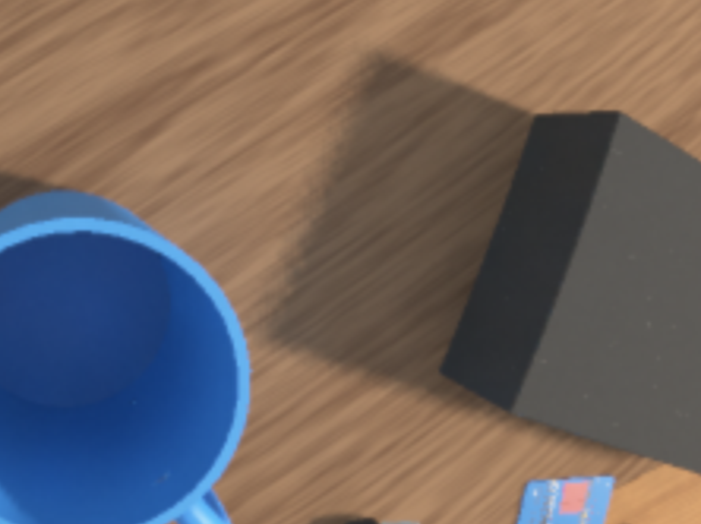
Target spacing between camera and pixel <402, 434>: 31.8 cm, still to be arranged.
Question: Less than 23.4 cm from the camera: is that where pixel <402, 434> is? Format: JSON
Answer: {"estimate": false}

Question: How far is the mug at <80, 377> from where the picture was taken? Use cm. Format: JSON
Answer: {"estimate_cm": 29.6}

